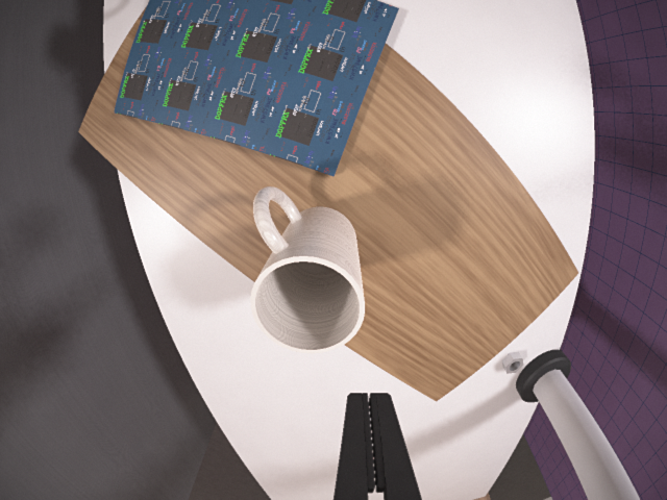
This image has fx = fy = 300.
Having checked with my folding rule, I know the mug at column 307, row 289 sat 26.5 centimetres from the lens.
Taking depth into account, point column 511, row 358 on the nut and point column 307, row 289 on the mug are 28.9 centimetres apart.
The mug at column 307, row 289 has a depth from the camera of 26.5 centimetres.
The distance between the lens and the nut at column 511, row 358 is 33.2 centimetres.
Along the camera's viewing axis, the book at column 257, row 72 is 22.3 centimetres out.
